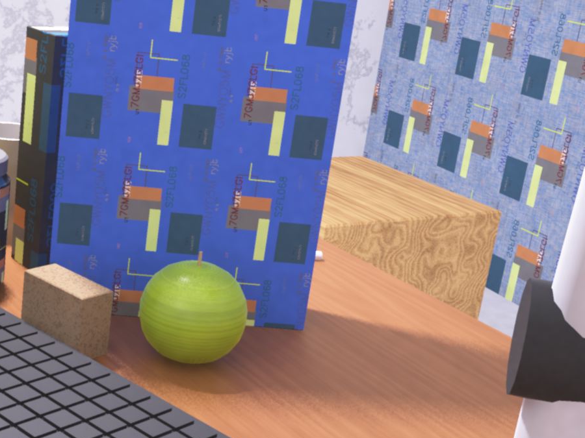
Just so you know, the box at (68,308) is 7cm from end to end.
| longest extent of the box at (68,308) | 7cm |
